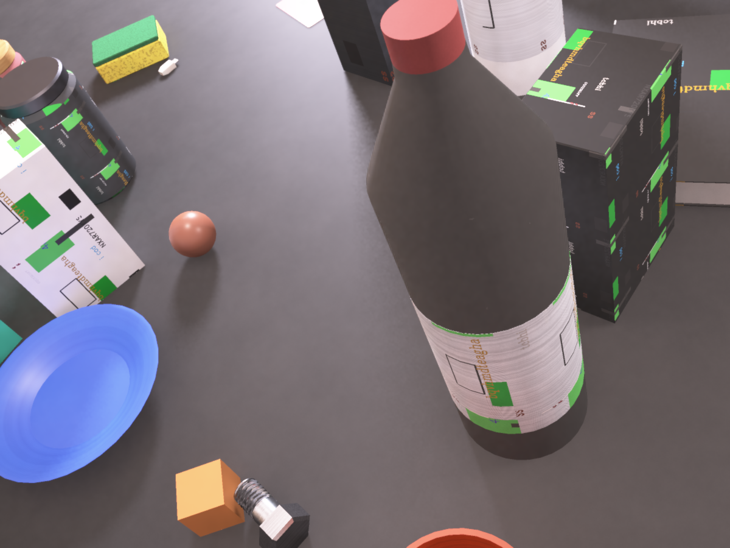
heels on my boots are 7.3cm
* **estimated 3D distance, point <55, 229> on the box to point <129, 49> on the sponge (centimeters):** 36.9
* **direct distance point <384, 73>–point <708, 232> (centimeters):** 35.9
